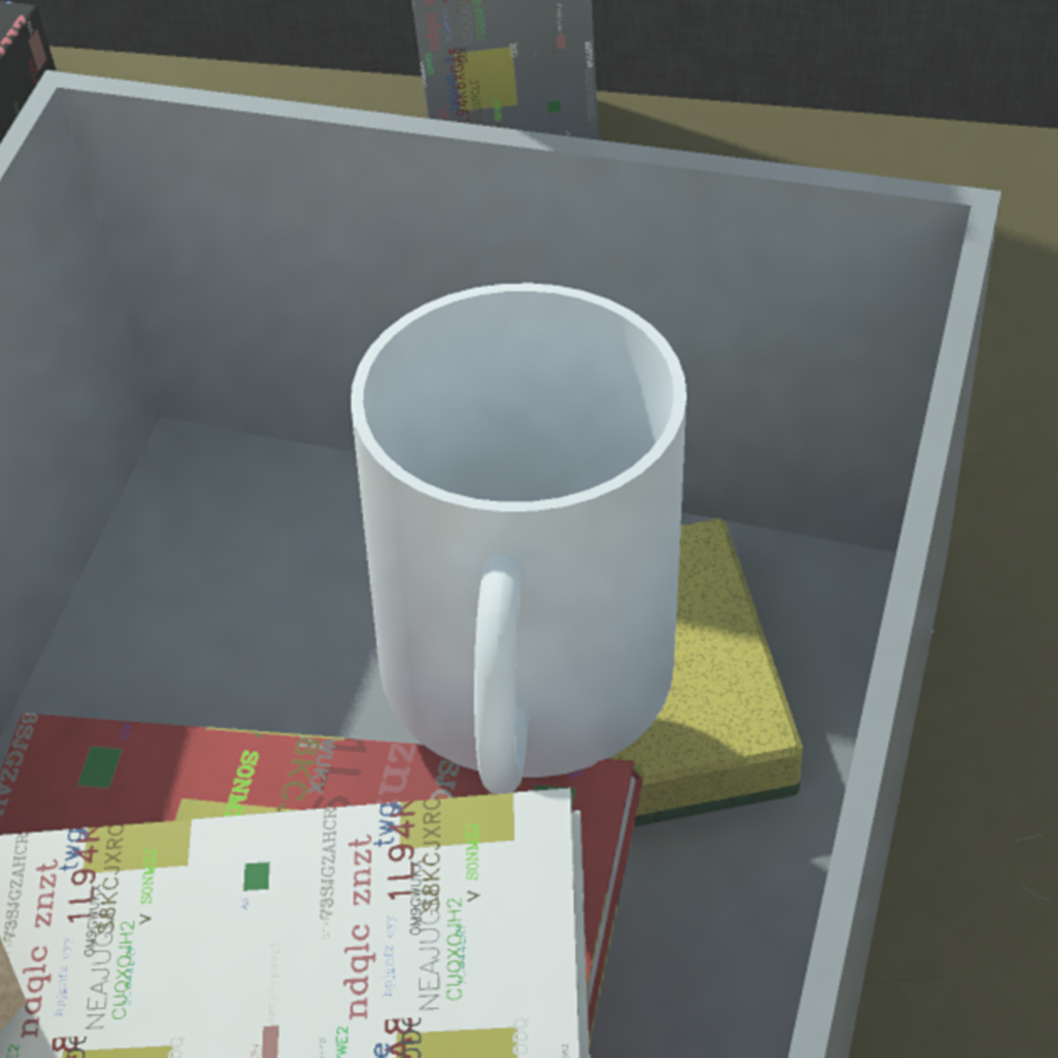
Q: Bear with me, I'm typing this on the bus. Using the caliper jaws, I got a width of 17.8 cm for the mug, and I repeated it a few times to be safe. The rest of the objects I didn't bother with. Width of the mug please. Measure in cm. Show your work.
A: Actual size = 17.8 cm (given)
Answer: 17.8 cm
